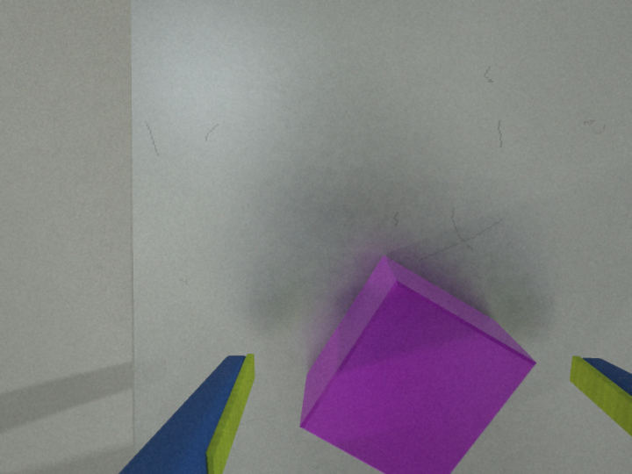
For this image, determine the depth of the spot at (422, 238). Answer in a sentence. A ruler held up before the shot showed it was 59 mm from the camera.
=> Along the camera's viewing axis, the spot at (422, 238) is 59 mm out.
